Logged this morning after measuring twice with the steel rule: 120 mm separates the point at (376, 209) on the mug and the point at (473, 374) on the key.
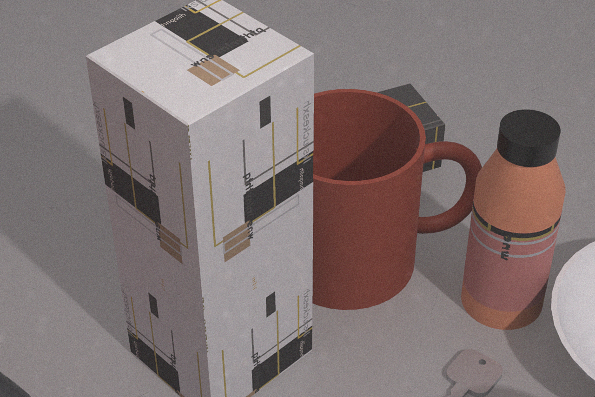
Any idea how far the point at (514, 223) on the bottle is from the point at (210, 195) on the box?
about 206 mm
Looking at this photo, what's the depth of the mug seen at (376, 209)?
about 718 mm
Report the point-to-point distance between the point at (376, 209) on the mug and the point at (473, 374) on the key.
120 mm
